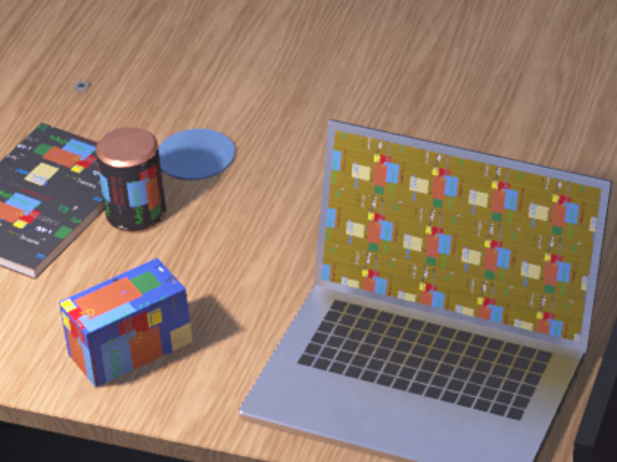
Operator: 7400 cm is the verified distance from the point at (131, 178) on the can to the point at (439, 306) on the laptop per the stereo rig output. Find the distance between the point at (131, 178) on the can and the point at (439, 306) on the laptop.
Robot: About 40 cm, going by the photo. Is 7400 cm a typo?
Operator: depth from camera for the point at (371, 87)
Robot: ~291 cm
